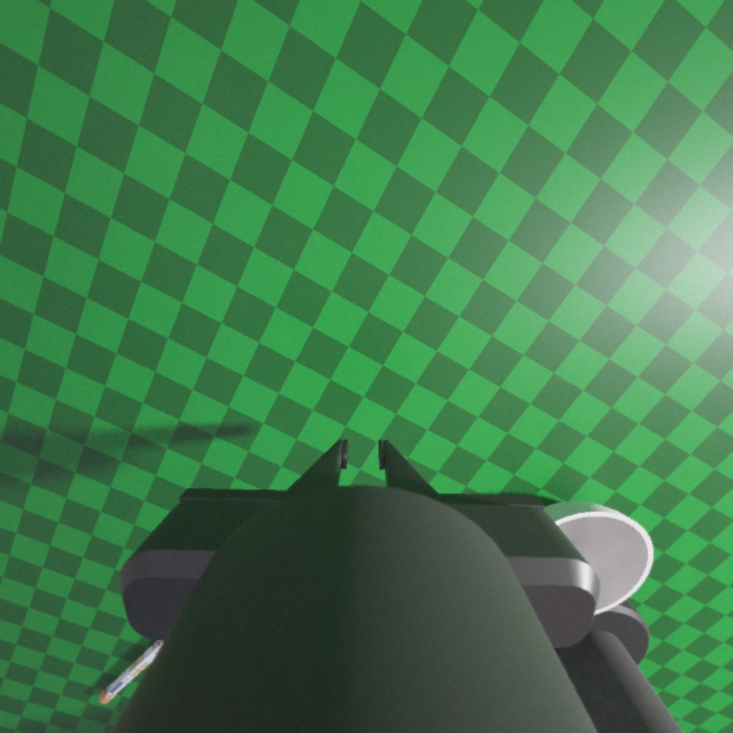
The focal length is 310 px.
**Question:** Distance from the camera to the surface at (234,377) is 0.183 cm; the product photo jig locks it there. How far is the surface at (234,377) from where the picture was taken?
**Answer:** It looks closer to 0.183 meters, so I'd double-check that 0.183 cm.

